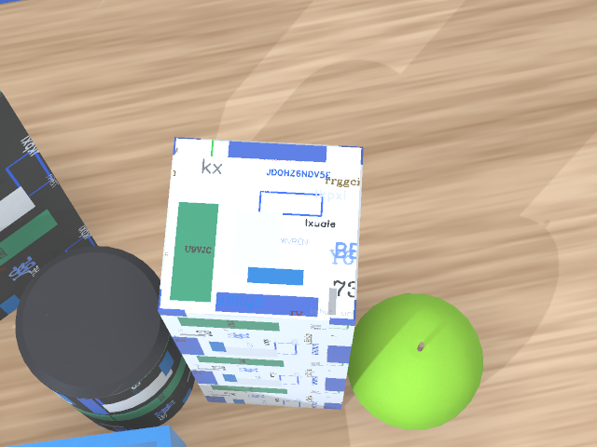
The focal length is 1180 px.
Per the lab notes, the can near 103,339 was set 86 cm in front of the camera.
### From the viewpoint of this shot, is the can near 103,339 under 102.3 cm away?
yep

